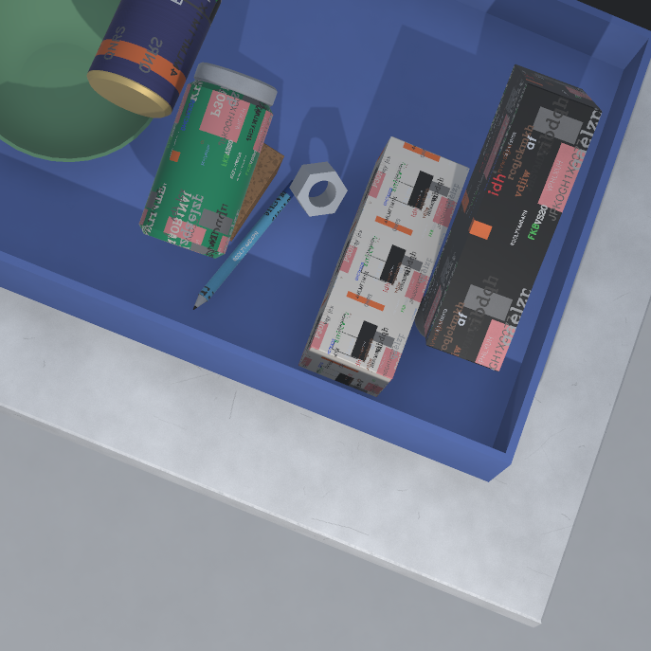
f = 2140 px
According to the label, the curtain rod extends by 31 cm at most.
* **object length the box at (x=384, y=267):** 20 cm
